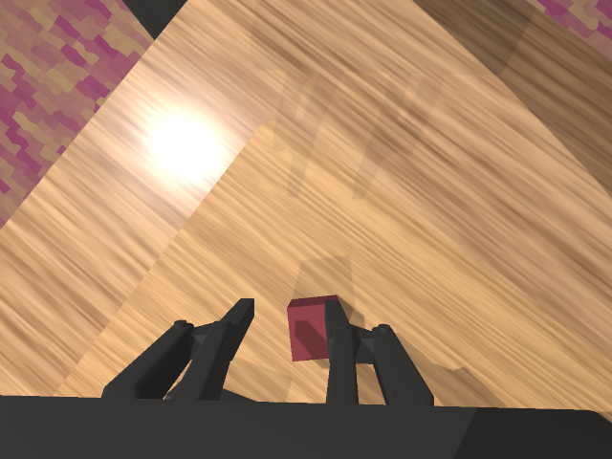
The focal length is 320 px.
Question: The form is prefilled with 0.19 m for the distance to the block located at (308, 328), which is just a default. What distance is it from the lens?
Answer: 0.2 m

